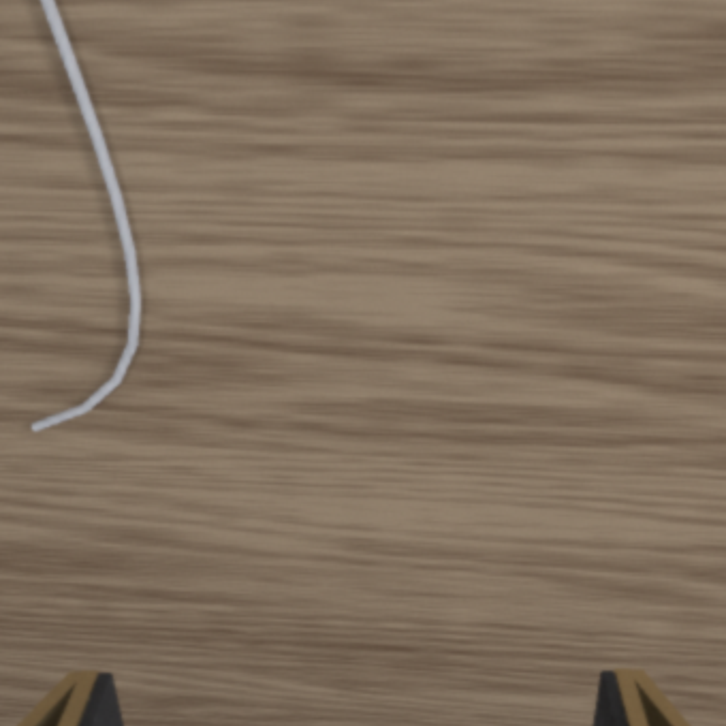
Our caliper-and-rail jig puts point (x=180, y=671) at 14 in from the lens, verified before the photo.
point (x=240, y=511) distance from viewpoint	12 in
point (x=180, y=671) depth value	14 in
